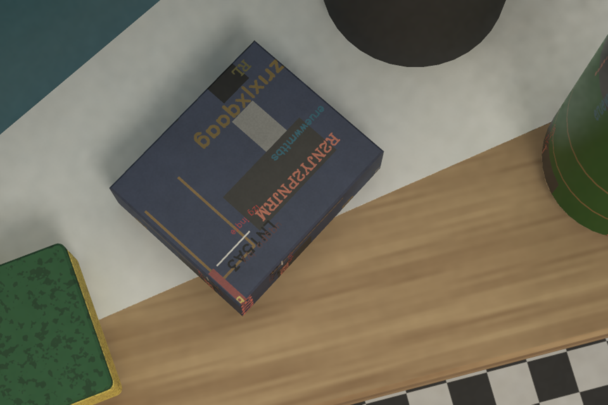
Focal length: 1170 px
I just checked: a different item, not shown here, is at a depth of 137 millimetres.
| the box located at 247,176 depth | 464 millimetres |
